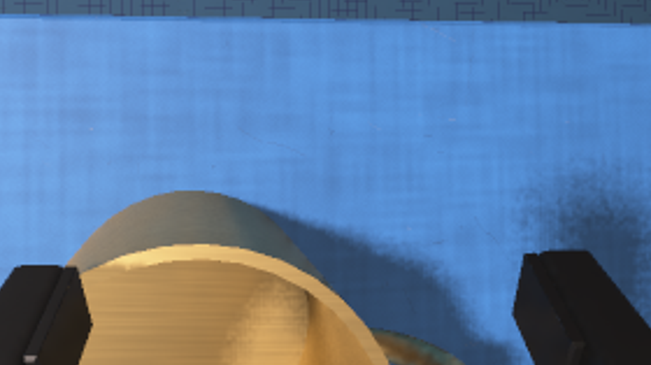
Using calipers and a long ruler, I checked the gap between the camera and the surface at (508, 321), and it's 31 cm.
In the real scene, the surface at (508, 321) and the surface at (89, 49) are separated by 24 cm, point to point.
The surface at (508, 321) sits 31 cm from the camera.
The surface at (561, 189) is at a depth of 31 cm.
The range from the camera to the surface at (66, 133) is 25.1 cm.
